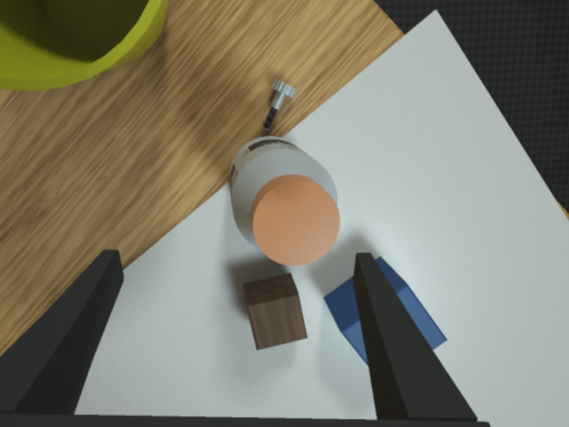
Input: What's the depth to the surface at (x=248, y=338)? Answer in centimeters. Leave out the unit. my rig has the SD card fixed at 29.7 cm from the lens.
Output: 26.5
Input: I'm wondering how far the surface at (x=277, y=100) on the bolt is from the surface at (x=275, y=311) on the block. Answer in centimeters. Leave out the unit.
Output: 10.5
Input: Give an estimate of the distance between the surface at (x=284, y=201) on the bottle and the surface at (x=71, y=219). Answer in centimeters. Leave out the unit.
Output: 13.8
